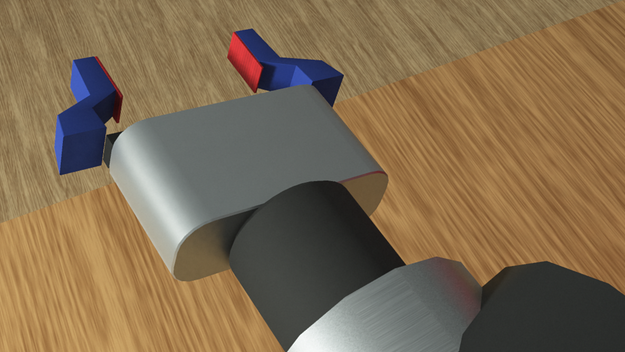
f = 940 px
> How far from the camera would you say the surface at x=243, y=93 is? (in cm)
210 cm
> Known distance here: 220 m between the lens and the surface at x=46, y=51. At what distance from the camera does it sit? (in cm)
Roughly 225 cm. The 220 m figure must have the wrong number or unit.
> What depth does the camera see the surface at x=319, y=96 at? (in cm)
39 cm
